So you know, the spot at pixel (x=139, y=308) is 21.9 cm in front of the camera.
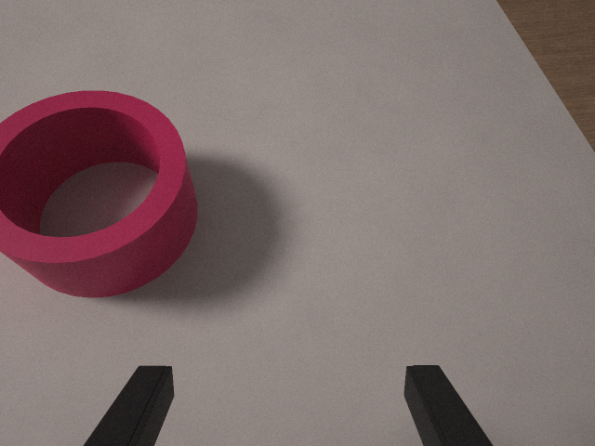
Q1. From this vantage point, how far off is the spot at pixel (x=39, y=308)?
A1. around 21.5 cm

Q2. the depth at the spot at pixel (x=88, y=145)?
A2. around 24.2 cm

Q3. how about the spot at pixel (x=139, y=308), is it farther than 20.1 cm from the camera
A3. yes

